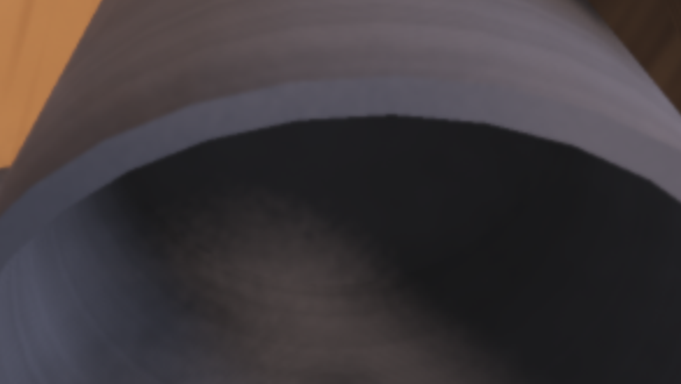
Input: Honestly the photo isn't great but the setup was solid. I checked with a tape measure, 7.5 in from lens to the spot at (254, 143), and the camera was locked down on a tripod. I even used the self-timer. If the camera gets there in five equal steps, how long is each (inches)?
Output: 1.5 in
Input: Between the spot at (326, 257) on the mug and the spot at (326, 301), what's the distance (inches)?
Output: about 0.4 in
